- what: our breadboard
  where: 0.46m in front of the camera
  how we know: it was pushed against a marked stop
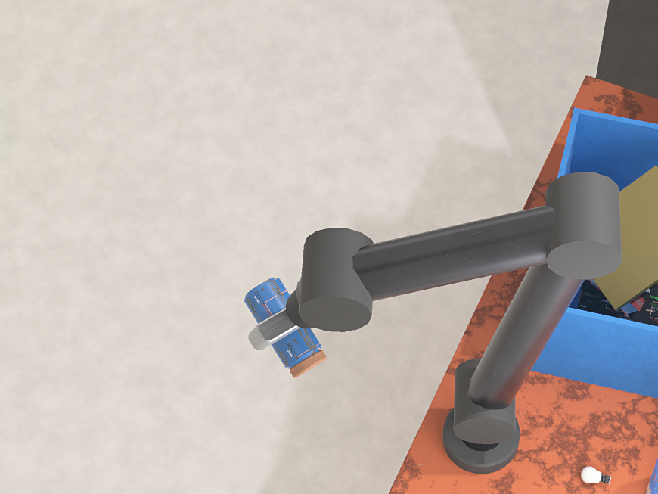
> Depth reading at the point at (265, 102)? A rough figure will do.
4.2m
